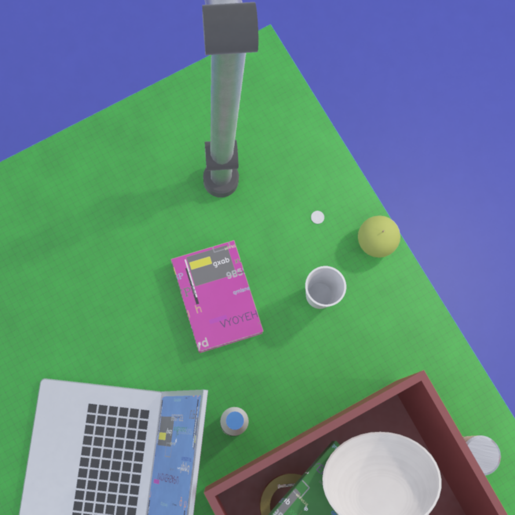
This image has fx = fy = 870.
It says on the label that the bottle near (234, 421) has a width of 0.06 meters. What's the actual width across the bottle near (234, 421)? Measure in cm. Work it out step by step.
True span ≈ 6.0 cm, as given
Answer: 6.0 cm
